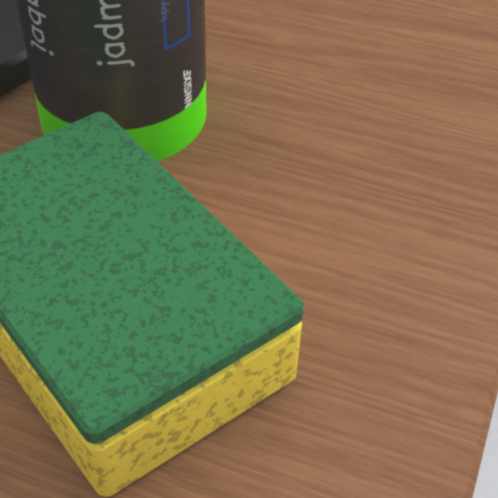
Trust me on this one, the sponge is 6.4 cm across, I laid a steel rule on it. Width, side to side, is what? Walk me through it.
Real span = 6.4 cm (given)
There's nothing to calculate: the width is 6.4 cm.
